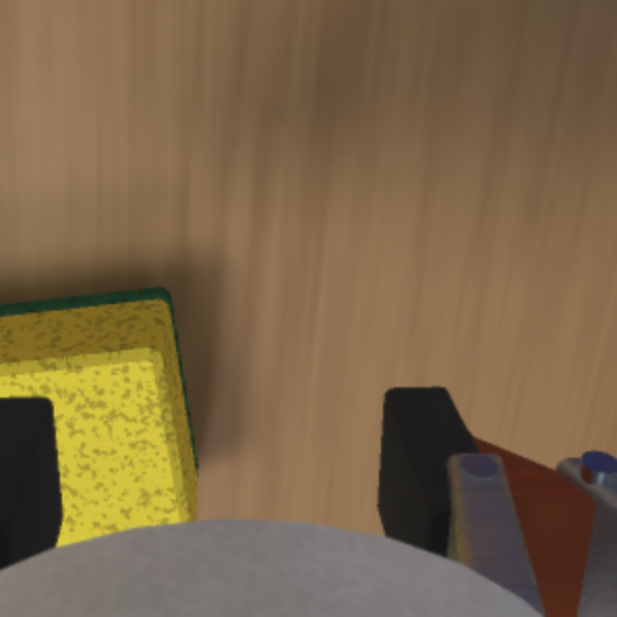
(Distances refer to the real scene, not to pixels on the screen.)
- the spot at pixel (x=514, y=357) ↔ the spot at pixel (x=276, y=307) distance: 2.6 inches
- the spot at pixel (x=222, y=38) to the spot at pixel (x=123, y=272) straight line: 2.5 inches
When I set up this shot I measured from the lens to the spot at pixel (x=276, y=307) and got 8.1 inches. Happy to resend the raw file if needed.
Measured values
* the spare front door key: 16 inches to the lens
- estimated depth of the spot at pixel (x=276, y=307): 8.1 inches
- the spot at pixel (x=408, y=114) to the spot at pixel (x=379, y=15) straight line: 1 inch
